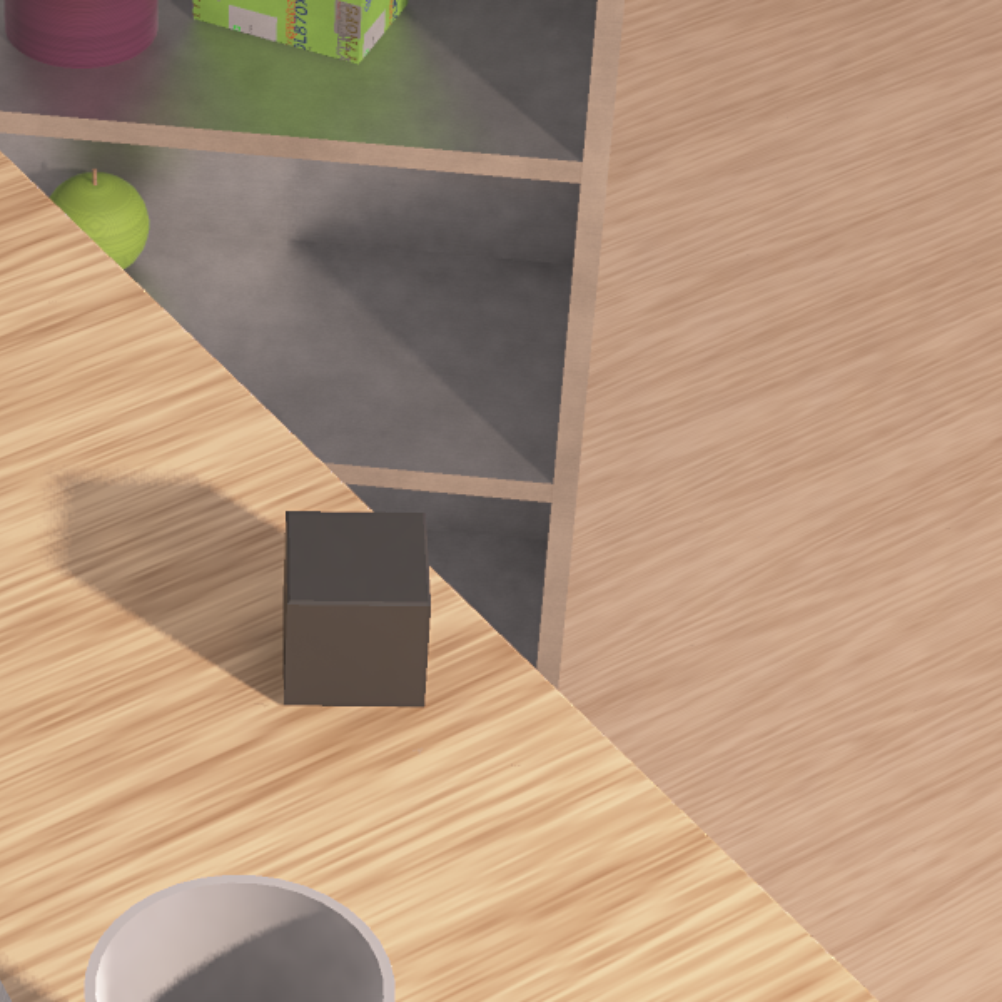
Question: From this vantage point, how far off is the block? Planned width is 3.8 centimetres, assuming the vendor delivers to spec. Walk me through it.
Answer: True size ≈ 4.6 cm
Edge pixels: (283, 608), (430, 608)
Size in the image = 430 - 283 = 147 px
Focal length ≈ 3770 px
Distance from the camera = focal length * true size / size in the image = 3770 * 4.6 / 147 = 118.0 cm
